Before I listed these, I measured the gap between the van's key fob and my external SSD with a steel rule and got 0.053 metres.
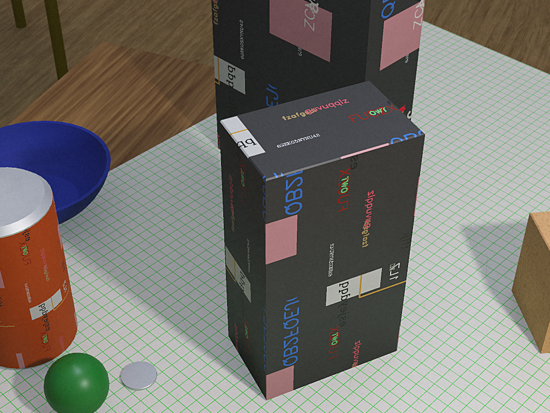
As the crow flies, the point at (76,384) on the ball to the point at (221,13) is 0.306 metres.
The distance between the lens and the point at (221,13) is 0.706 metres.
